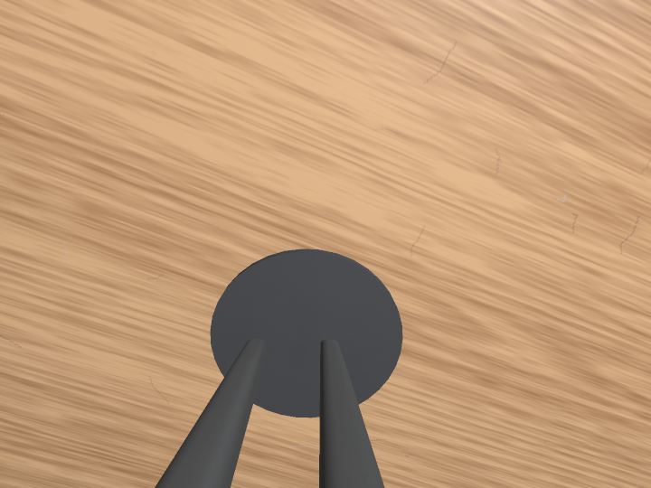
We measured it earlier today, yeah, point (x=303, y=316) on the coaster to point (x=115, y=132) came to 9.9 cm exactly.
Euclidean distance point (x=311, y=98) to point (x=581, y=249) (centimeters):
12.4
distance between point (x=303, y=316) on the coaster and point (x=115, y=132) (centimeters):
9.9
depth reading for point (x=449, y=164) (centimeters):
12.1
